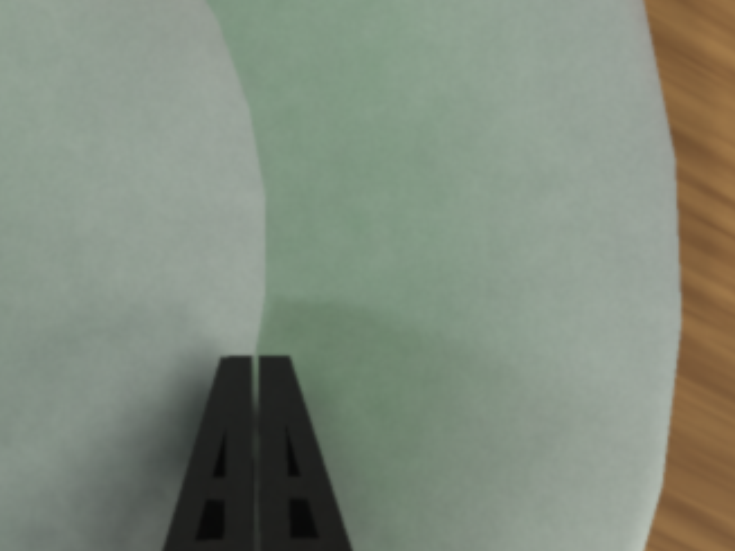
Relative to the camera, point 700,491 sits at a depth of 192 millimeters.
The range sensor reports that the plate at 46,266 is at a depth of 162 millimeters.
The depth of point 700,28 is 201 millimeters.
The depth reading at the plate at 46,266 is 162 millimeters.
